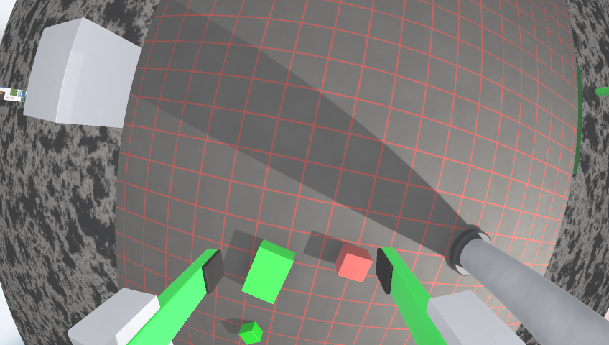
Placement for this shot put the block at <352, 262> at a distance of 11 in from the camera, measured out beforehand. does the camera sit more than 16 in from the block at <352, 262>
No

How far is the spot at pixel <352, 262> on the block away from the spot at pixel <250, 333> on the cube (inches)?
Roughly 7 in

